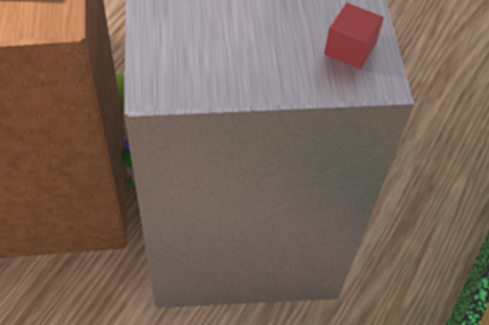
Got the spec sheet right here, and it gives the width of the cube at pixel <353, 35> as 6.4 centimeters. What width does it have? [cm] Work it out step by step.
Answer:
Actual size ≈ 6.4 cm (from the question)
There's nothing to calculate: the width is 6.4 cm.
